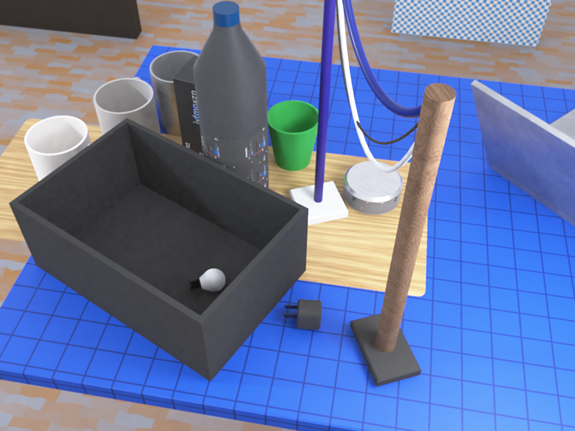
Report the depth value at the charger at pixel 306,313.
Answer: Roughly 0.775 meters from the viewpoint.
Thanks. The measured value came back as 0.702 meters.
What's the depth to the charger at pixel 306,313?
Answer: The depth is 0.702 meters.
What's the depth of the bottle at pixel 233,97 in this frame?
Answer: 0.687 meters from the camera.
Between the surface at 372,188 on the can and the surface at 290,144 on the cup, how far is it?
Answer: I get 0.123 meters.
